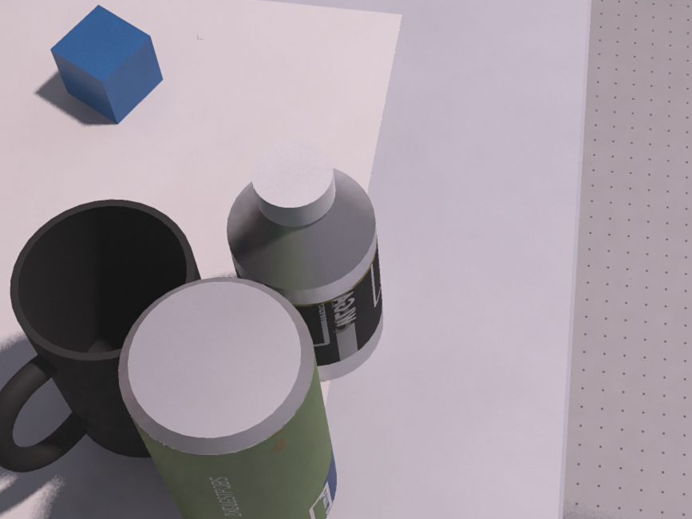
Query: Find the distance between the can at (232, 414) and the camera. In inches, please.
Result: 17 inches
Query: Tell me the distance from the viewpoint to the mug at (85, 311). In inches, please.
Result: 22.1 inches
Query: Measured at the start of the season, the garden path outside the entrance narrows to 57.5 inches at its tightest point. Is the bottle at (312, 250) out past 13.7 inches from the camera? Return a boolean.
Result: true
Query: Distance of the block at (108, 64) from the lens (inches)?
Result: 24.5 inches
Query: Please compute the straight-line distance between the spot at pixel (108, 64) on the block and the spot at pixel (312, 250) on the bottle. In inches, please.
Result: 7.3 inches
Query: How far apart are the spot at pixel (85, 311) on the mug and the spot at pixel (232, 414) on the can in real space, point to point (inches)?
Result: 6 inches
